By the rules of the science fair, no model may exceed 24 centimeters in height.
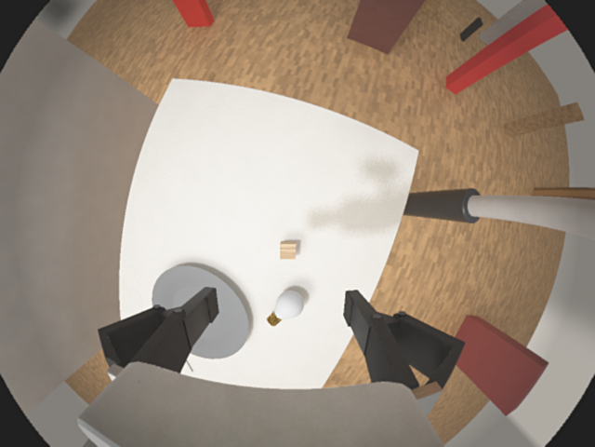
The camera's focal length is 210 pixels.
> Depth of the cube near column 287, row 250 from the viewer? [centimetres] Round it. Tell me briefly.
The distance from the camera to the cube near column 287, row 250 is 37 centimeters.
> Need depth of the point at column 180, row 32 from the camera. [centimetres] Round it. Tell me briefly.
Along the camera's viewing axis, the point at column 180, row 32 is 95 centimeters out.
